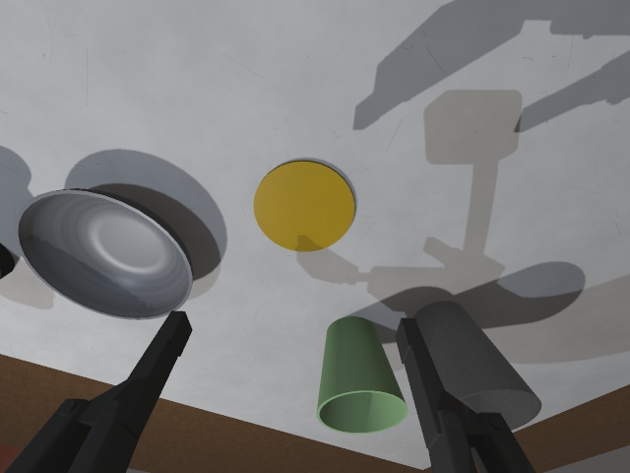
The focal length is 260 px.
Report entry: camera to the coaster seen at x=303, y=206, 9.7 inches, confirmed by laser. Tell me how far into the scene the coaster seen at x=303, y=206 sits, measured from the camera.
9.7 inches
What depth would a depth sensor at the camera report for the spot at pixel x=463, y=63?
7.4 inches
